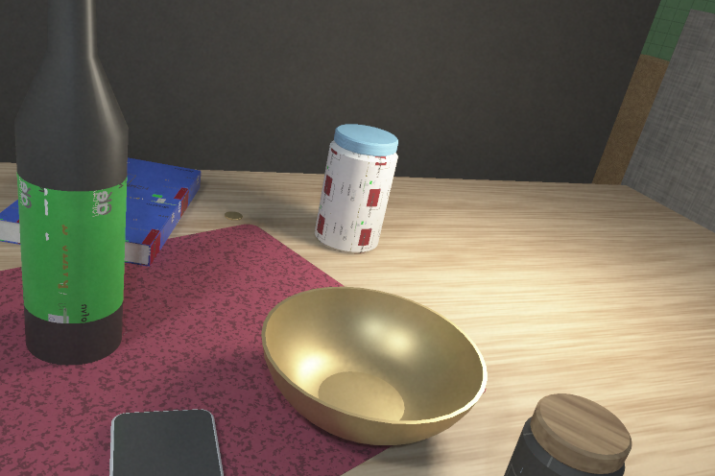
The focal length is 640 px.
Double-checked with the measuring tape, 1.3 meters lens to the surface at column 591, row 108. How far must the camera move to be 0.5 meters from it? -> That would be 0.8 meters.
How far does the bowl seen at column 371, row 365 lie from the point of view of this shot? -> 0.567 meters from the camera.
